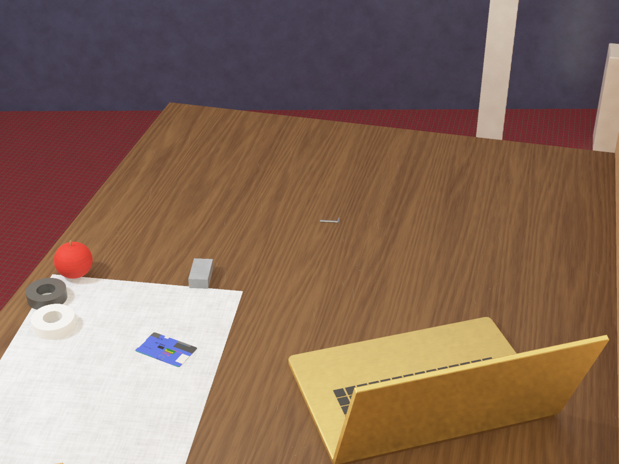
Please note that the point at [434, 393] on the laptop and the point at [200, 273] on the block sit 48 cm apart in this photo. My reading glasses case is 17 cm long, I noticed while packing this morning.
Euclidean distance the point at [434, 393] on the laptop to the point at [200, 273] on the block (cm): 48
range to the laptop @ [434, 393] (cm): 106
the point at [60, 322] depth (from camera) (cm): 134
